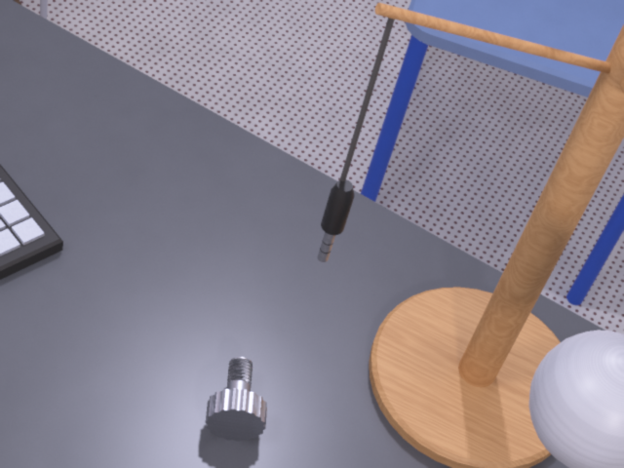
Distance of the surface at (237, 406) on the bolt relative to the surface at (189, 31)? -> Approx. 1669 mm
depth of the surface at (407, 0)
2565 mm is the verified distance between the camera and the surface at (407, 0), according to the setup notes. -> 2565 mm
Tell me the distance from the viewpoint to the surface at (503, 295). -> Approx. 805 mm
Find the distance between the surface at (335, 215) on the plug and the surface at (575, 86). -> Approx. 1177 mm
